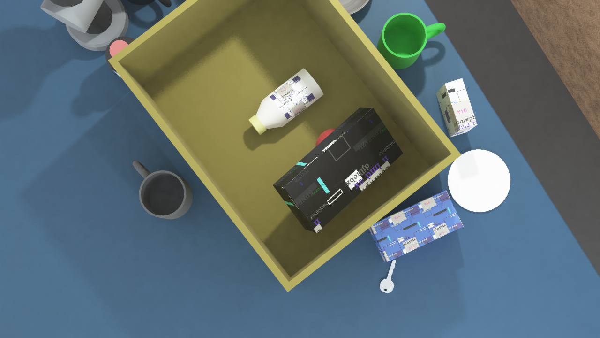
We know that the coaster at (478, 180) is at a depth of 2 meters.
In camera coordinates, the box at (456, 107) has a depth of 1.89 meters.
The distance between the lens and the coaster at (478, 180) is 2 meters.
